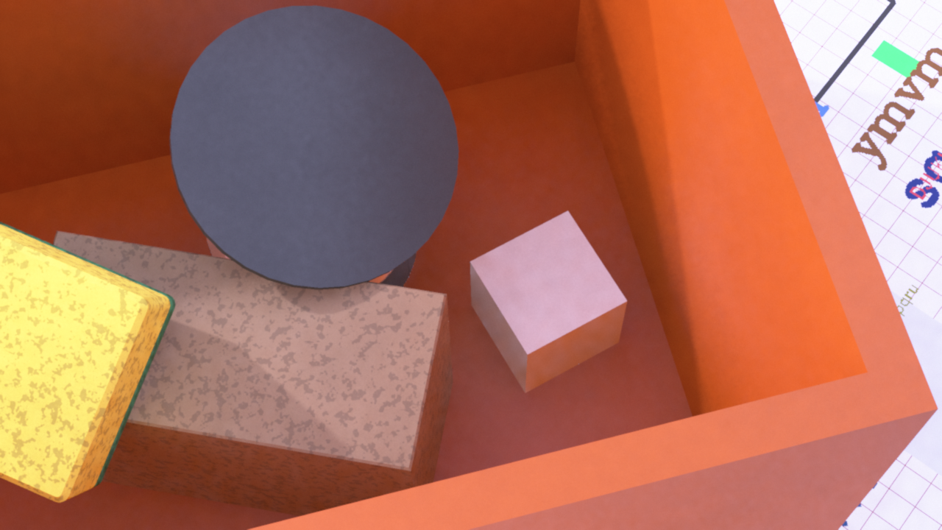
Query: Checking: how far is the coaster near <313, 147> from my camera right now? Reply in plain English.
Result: Somewhere near 540 millimeters.
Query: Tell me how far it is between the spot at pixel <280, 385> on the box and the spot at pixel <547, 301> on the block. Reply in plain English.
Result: About 117 millimeters, straight-line.
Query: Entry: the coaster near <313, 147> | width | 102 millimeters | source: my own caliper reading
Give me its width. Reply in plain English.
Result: You said it's 102 millimeters.
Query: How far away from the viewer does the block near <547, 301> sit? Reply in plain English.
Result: Depth: 591 millimeters.
